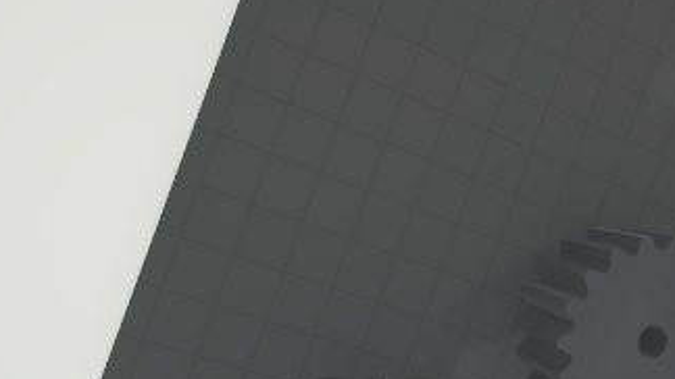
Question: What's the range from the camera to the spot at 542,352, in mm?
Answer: 161

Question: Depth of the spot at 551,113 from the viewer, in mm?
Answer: 169

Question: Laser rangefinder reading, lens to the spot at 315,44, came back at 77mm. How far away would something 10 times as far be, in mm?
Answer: 770

